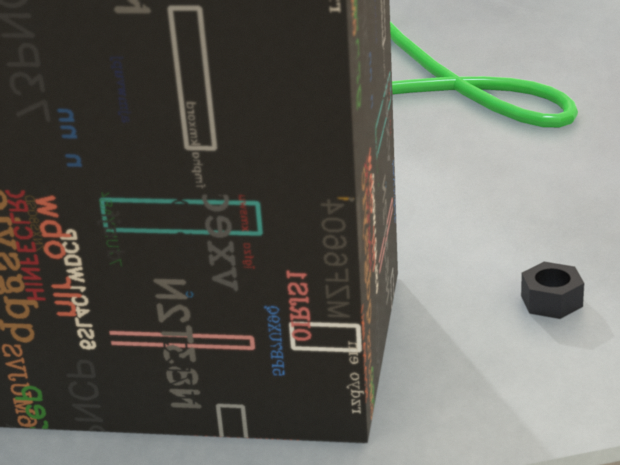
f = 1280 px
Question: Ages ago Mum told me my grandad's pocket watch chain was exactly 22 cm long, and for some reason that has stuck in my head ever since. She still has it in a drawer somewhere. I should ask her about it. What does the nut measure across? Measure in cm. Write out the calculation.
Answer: Depth ~ 29.3 cm
Edges: (521, 288), (583, 291)
Size in the image = sqrt((583 - 521)**2 + (291 - 288)**2) = 62 px
Physical size = depth * size in the image / focal length = 29.3 * 62 / 1280 = 1.4 cm
